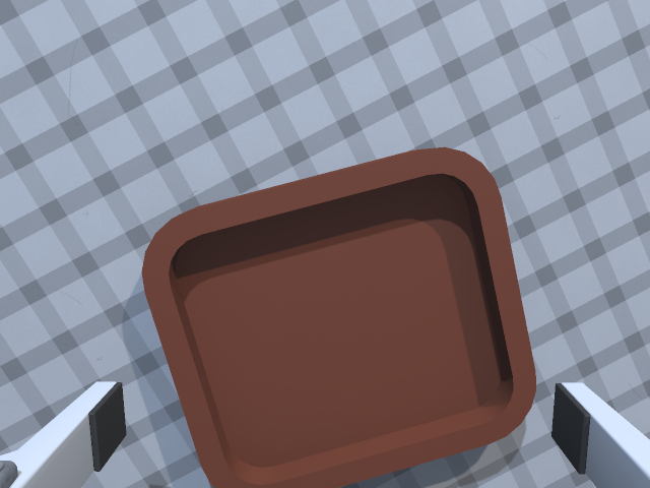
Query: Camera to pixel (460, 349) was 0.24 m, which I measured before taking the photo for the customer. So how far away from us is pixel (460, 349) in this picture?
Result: 0.24 m
